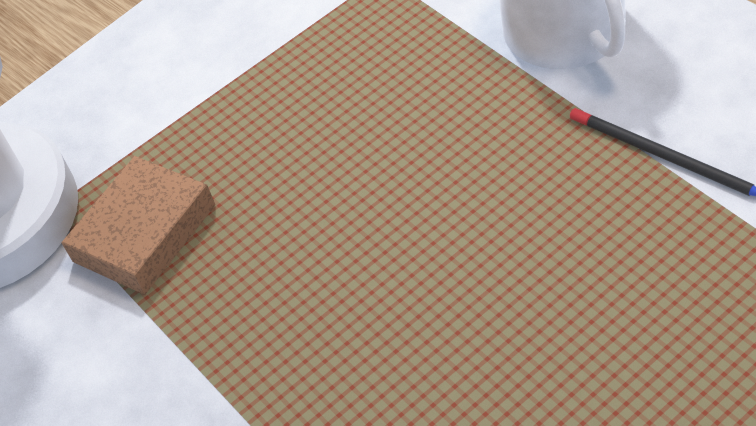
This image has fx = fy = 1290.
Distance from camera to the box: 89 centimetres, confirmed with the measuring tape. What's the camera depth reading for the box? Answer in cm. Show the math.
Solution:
Distance from the camera ≈ 89.0 cm (as stated)
No estimate is needed, so the answer is 89.0 cm.
